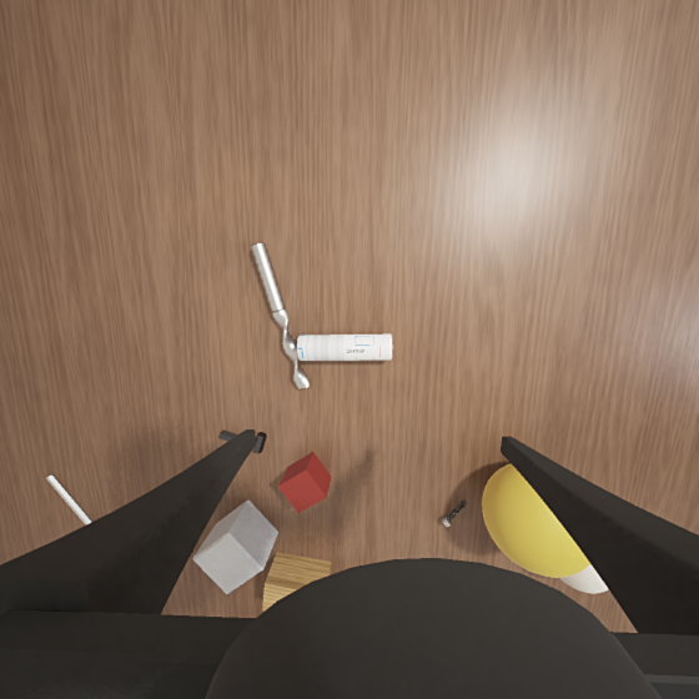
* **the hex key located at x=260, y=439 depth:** 23 centimetres
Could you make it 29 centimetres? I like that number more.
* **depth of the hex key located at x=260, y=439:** 23 centimetres
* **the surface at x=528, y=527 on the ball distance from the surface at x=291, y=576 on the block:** 18 centimetres
